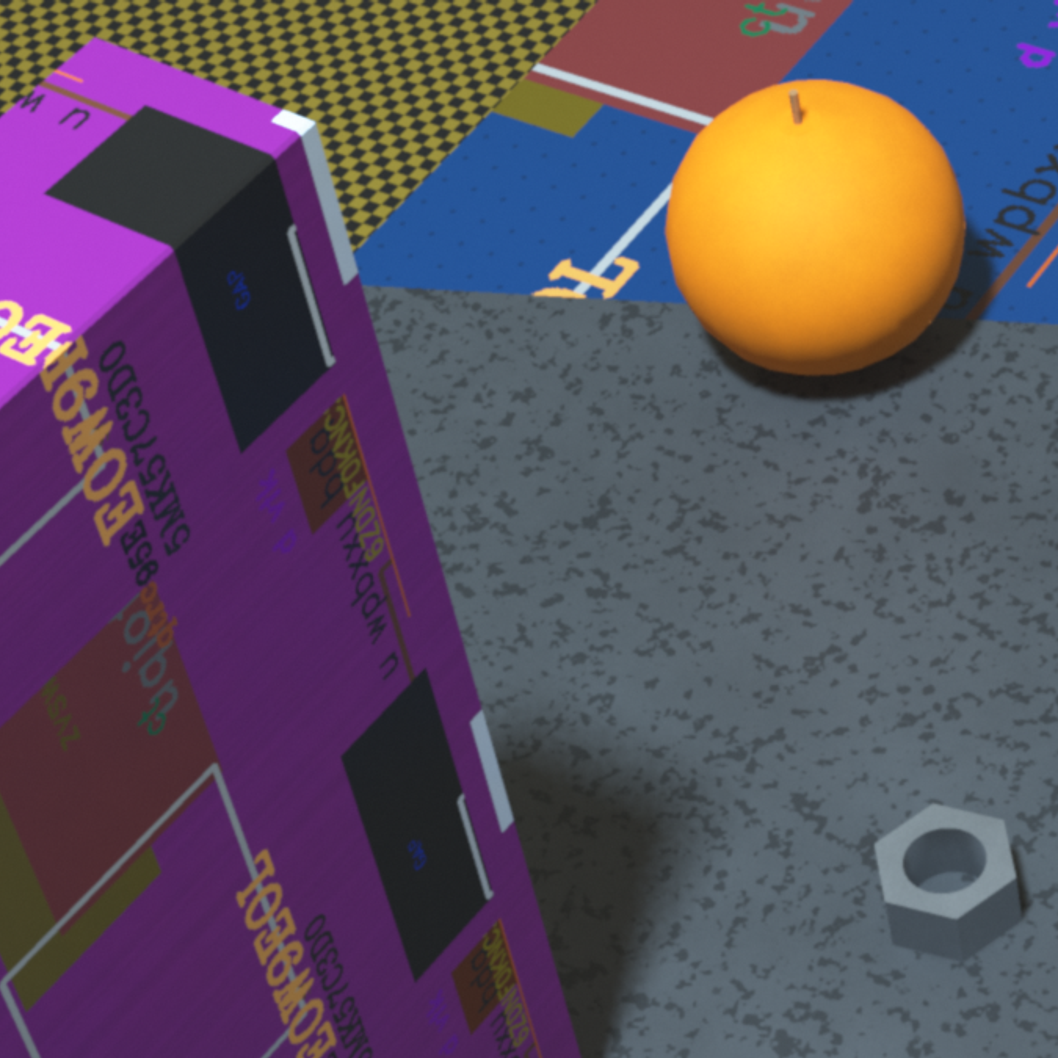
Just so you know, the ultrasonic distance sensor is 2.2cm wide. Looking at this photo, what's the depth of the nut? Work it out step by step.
True span ≈ 3.1 cm
Edge pixels: (884, 894), (1012, 871)
Apparent span = √((1012 - 884)² + (894 - 871)²) = 130 px
Focal length ≈ 3810 px
Distance = focal length × true span / apparent span = 3810 × 3.1 / 130 = 90.9 cm
